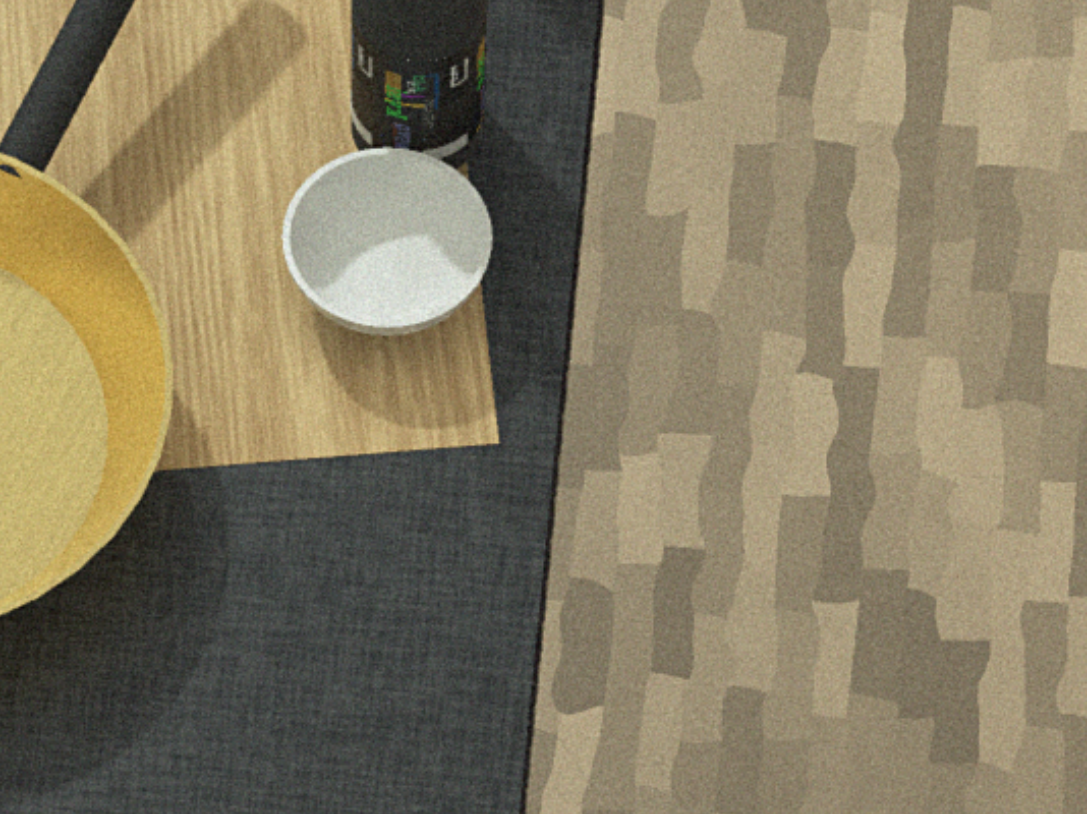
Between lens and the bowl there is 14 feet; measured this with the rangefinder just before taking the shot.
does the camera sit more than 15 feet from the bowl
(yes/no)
no
